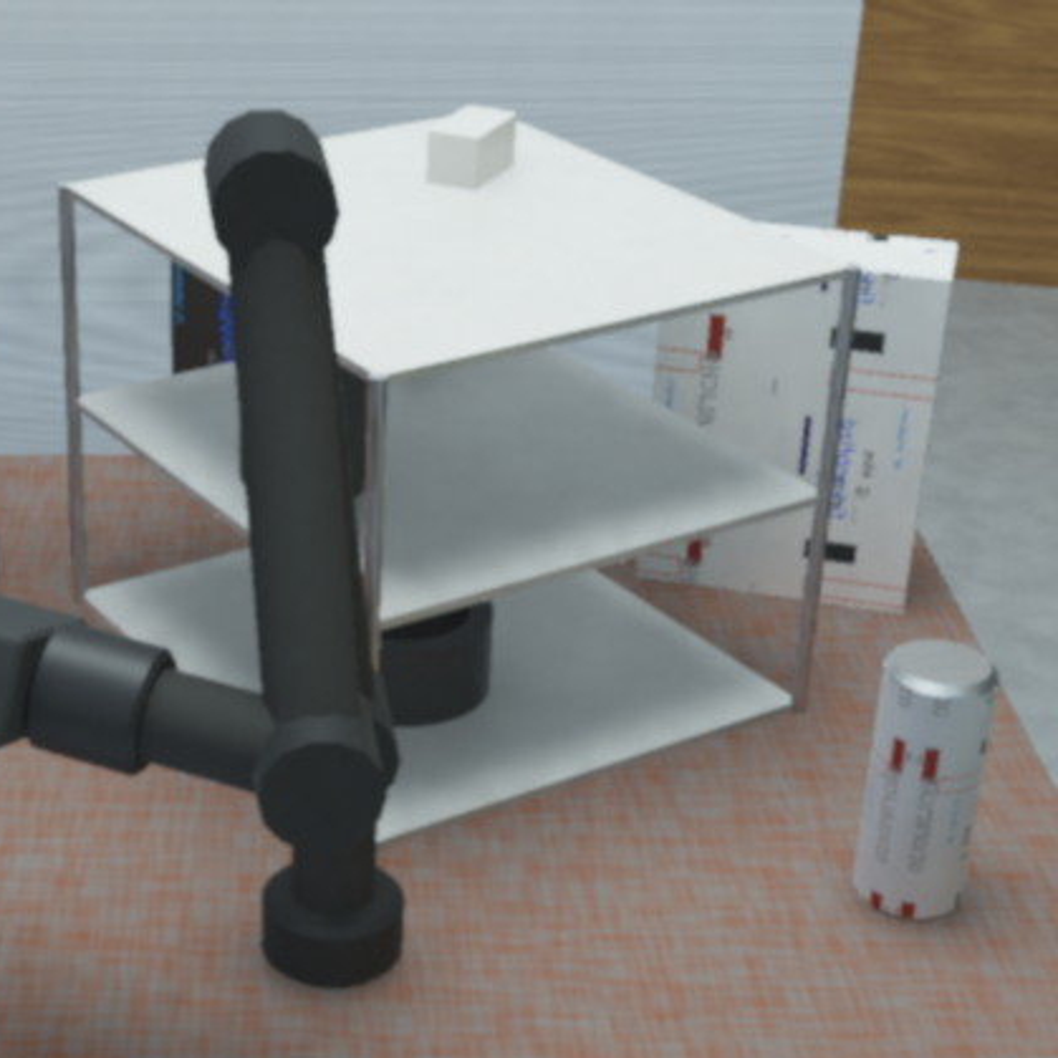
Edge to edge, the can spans 5.1 cm.
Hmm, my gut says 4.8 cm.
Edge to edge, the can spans 5.1 cm.
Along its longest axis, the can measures 13.9 cm.
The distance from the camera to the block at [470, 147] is 134.4 cm.
